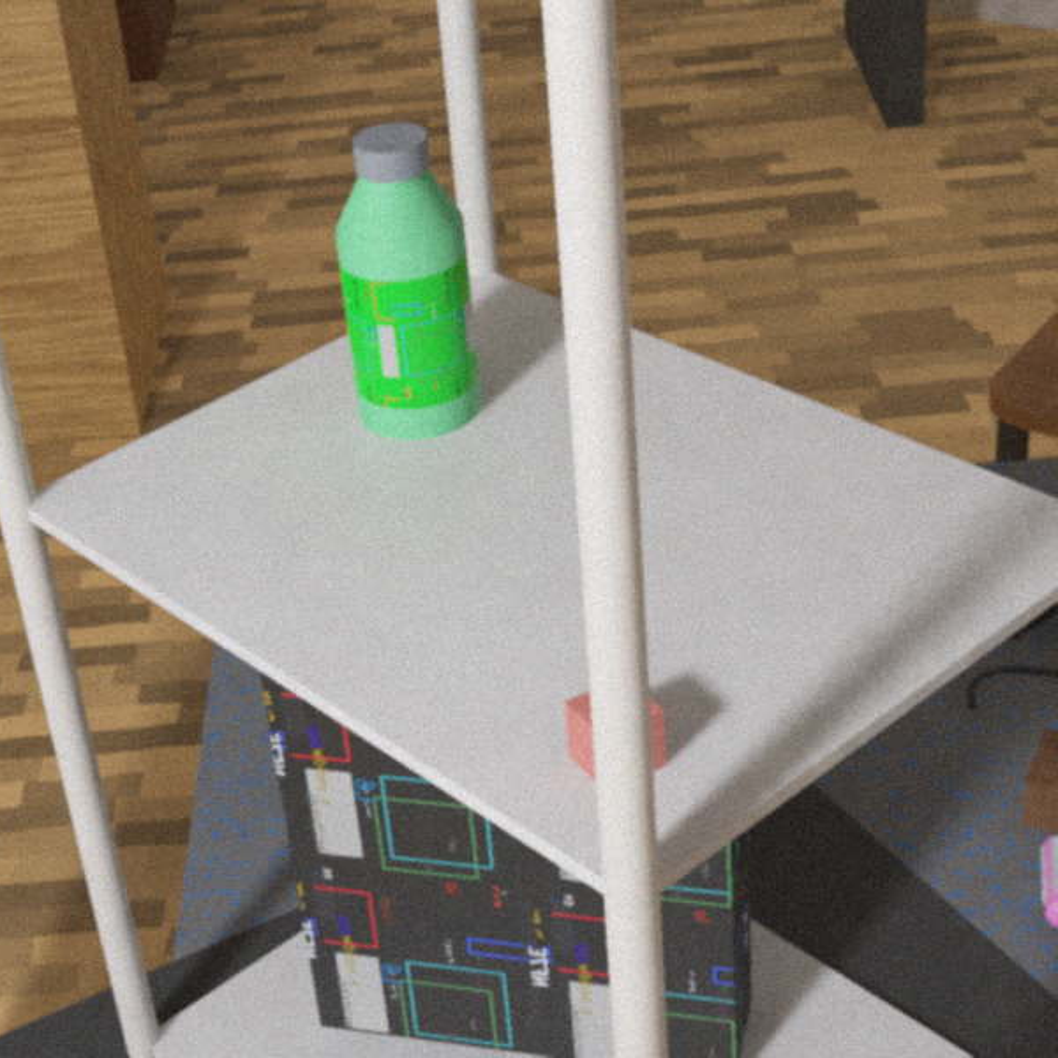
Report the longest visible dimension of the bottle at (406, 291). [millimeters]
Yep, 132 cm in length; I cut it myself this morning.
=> Roughly 132 mm. The 132 cm figure must have the wrong number or unit.
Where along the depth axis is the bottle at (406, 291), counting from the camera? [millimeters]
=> That's 881 mm.
